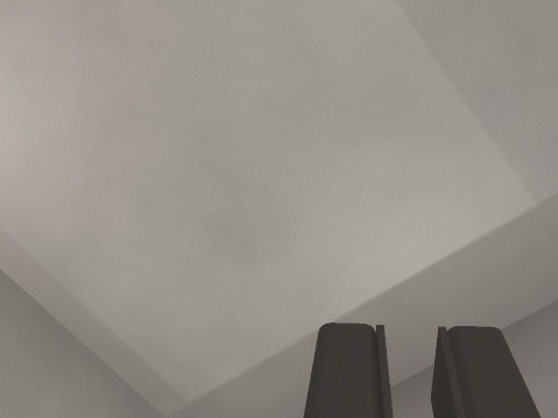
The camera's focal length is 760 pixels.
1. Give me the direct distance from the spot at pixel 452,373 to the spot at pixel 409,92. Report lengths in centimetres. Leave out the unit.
17.2
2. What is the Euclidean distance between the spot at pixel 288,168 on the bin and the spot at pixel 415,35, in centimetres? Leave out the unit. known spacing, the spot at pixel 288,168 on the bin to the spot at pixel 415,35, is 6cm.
6
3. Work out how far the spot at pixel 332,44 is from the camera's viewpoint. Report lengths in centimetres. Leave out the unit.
23
